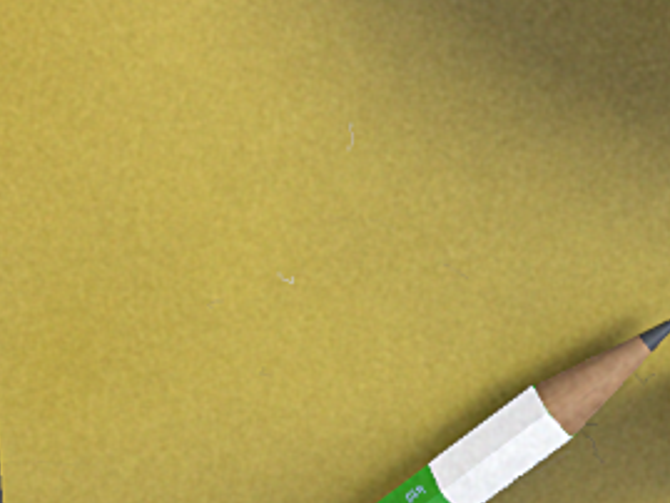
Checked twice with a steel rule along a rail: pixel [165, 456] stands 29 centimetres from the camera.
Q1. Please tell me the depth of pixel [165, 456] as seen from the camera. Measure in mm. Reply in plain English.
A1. 290 mm.

